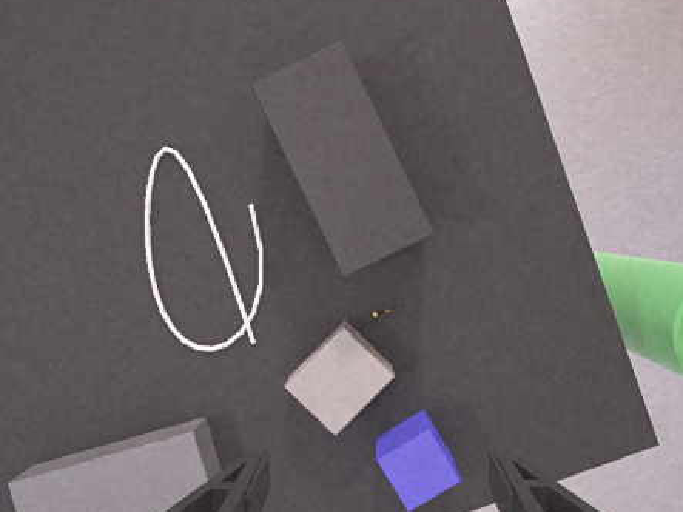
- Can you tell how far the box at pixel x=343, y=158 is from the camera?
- 35.9 cm
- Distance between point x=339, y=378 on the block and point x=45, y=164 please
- 26.7 cm
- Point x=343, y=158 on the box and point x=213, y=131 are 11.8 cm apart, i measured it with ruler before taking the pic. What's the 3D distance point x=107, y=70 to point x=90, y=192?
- 9 cm
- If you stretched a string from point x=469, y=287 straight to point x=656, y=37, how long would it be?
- 116.7 cm
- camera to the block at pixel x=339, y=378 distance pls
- 39.6 cm
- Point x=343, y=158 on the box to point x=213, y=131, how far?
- 11.8 cm
